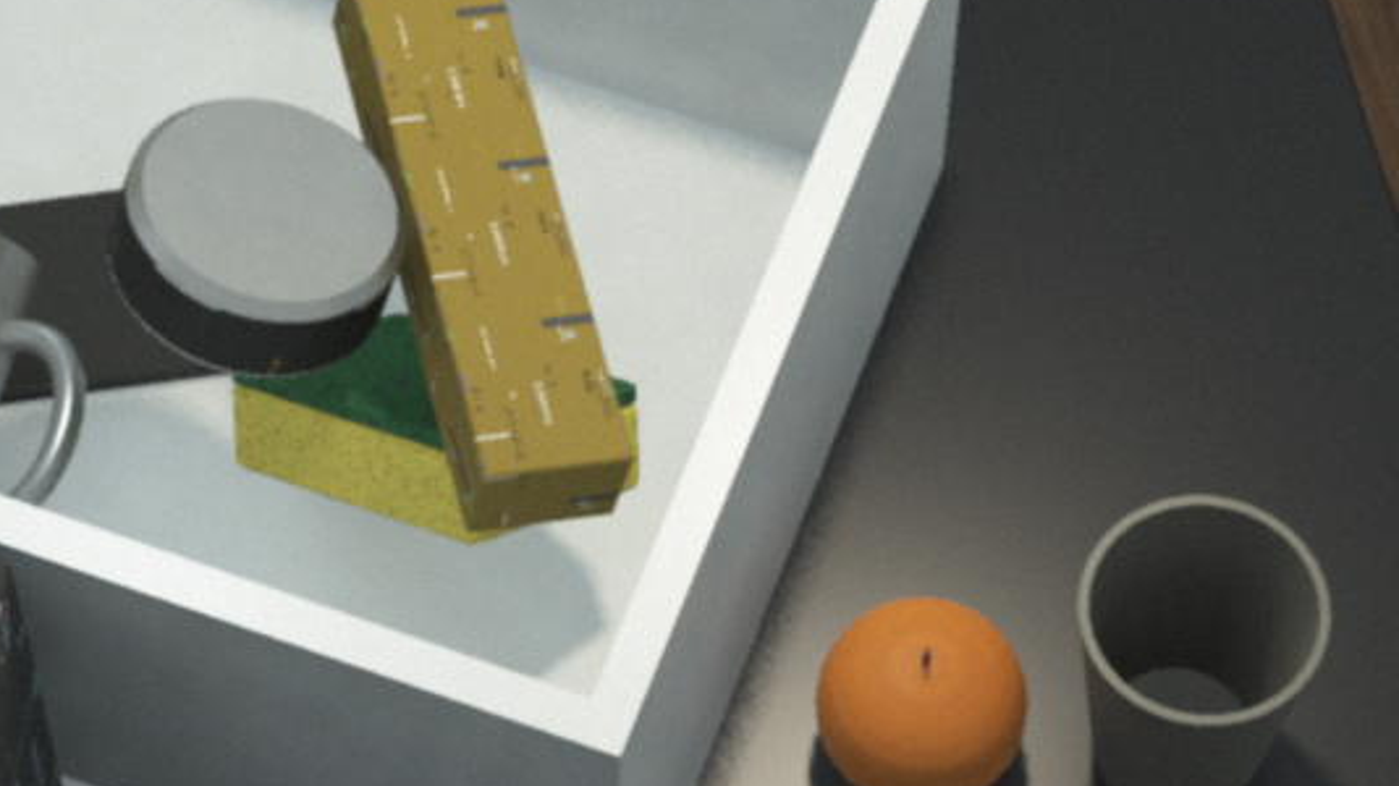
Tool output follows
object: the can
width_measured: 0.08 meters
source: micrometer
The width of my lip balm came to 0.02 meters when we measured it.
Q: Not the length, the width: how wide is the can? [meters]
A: 0.08
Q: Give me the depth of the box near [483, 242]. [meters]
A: 1.63
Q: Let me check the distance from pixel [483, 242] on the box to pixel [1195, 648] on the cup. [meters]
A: 0.26
